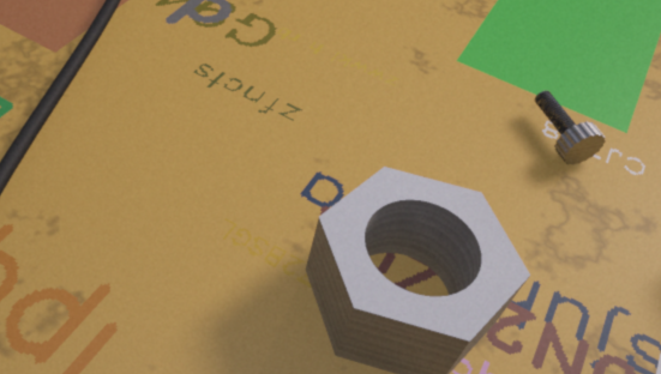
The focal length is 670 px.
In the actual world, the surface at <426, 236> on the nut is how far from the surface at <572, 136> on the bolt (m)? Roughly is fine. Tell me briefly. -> Straight line: 0.06 m.
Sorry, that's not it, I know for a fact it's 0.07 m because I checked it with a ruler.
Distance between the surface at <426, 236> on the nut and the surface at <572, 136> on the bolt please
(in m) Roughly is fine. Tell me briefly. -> From what you told me, 0.07 m.
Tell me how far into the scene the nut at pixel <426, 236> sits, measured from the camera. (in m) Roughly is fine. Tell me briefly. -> The depth is 0.19 m.
